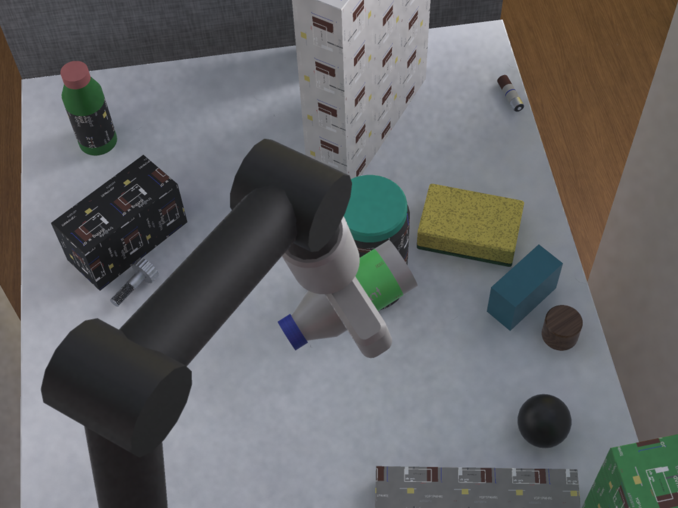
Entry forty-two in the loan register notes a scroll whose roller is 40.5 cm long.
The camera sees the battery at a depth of 132.2 cm.
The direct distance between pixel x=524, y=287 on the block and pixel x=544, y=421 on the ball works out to 15 cm.
